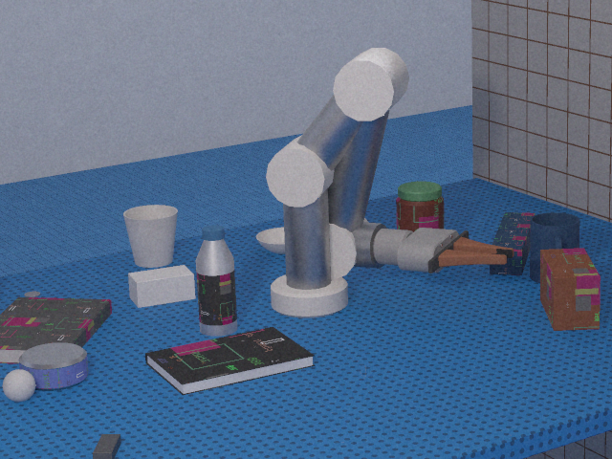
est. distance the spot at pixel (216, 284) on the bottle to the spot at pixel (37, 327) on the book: 0.25 m
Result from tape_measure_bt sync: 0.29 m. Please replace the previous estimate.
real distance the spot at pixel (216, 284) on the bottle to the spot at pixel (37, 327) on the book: 0.29 m
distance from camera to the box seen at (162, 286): 2.71 m
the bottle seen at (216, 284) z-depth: 2.54 m
